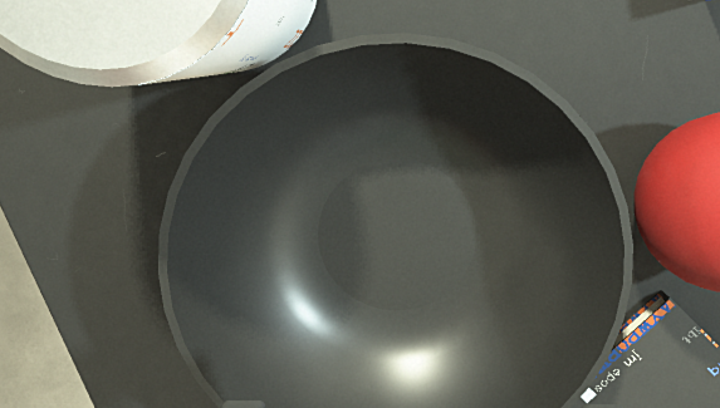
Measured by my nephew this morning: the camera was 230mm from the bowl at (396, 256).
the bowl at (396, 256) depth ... 230mm.
